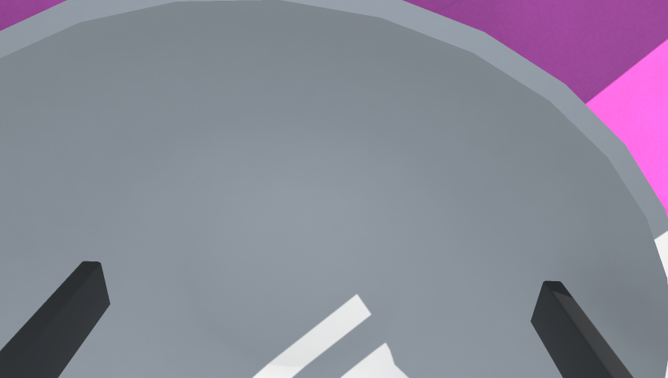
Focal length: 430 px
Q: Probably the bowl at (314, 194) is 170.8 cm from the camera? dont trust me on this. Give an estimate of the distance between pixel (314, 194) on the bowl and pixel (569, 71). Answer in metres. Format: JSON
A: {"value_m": 0.073}
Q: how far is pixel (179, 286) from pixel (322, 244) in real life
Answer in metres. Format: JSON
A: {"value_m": 0.047}
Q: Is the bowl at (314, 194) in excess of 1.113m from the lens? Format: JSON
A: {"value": false}
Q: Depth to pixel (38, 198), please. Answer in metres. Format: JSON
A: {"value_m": 0.099}
